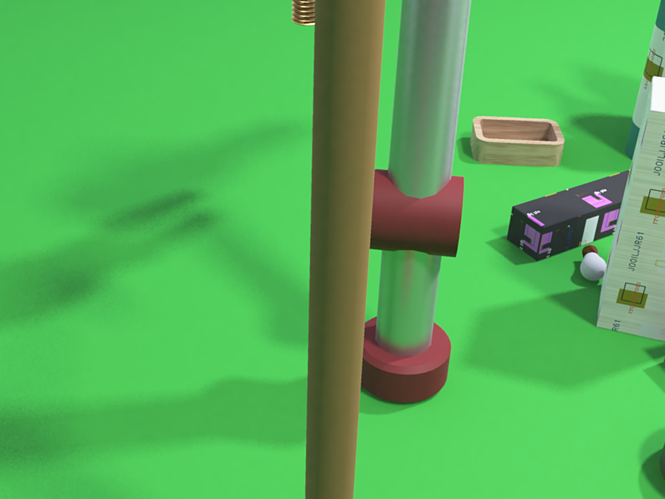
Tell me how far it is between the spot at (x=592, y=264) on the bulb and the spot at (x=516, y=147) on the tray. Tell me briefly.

My estimate is 22.4 centimetres.

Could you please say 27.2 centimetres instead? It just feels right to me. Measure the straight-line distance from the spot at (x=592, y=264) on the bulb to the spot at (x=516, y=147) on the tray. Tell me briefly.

22.4 centimetres

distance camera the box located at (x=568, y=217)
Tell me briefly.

Depth: 80.5 centimetres.

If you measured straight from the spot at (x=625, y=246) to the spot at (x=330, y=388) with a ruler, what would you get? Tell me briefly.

approx 39.2 centimetres

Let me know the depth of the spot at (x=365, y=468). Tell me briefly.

It's roughly 59.3 centimetres from the lens.

